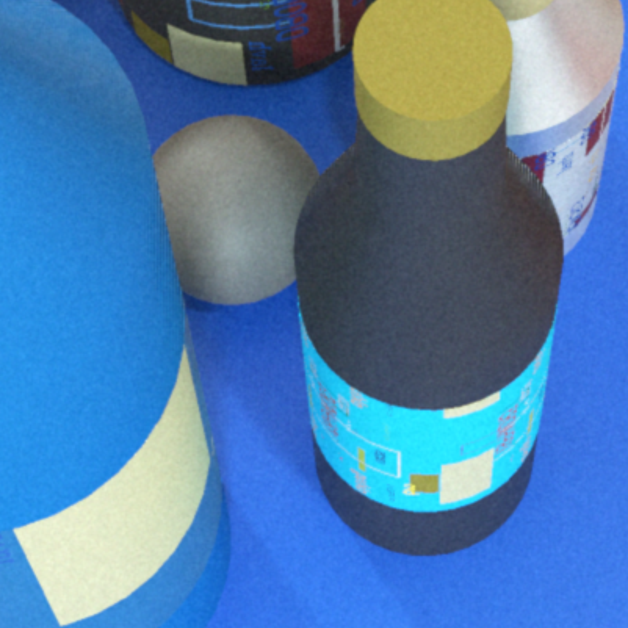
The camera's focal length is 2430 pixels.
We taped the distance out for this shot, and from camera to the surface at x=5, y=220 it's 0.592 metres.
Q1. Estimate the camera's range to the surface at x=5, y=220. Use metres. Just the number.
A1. 0.592

